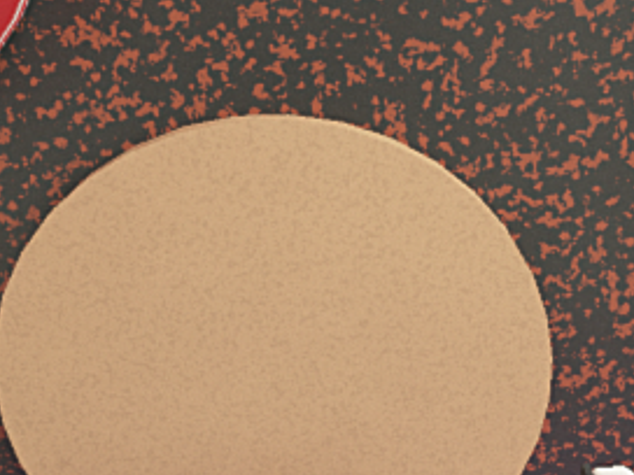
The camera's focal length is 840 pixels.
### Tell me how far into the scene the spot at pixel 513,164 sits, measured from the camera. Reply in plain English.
Relative to the camera, the spot at pixel 513,164 sits at a depth of 0.14 metres.

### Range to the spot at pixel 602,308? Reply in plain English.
The spot at pixel 602,308 is at a depth of 0.15 metres.

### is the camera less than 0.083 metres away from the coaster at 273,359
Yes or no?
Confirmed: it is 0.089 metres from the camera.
no

